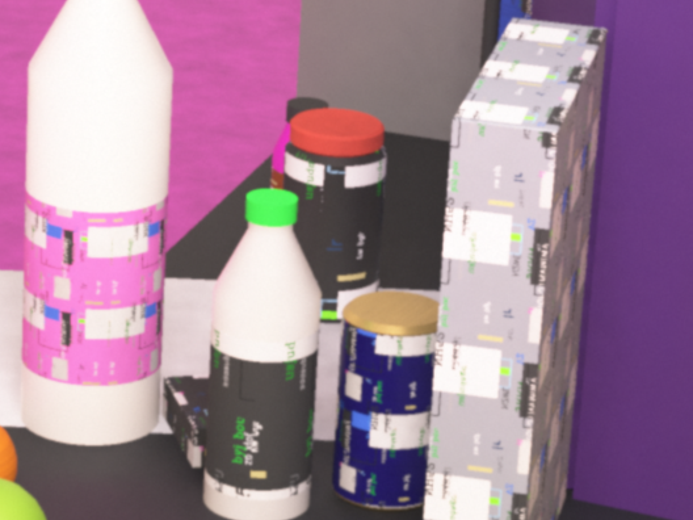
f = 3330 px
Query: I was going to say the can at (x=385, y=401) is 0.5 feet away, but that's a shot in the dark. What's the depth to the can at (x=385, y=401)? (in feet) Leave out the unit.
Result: 6.5
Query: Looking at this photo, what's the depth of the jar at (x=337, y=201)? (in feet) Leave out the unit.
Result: 7.4
